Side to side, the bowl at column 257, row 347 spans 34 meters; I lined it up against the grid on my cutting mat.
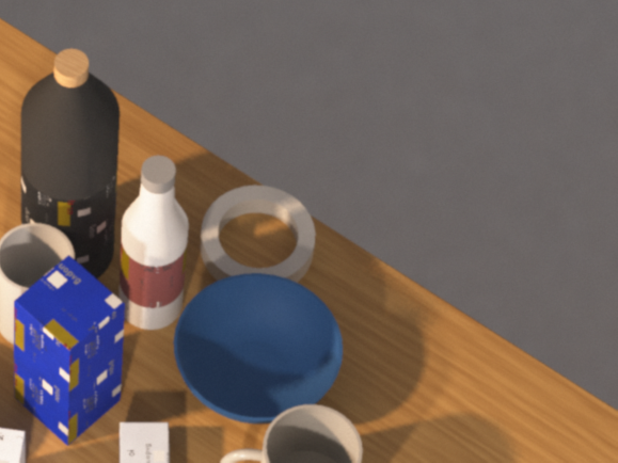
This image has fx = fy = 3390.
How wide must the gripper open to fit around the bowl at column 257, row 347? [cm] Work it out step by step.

34 meters can't be right, so I'll go by the picture.
Distance ≈ 311.1 cm
Endpoints: (182, 378), (332, 314)
Size in pixels = √((332 − 182)² + (378 − 314)²) = 163 px
Actual size = distance × size in pixels ÷ focal length = 311.1 × 163 ÷ 3390 = 15.0 cm
